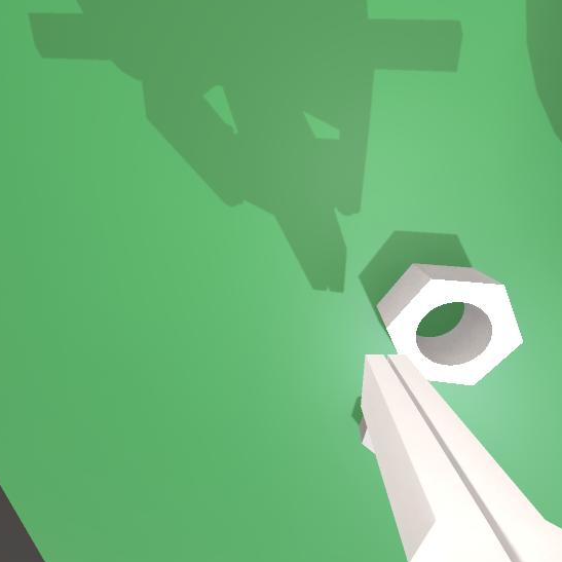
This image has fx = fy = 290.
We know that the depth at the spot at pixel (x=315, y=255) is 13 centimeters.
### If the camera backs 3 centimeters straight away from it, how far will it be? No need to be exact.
16 centimeters

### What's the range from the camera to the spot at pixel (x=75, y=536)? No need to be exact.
22 centimeters

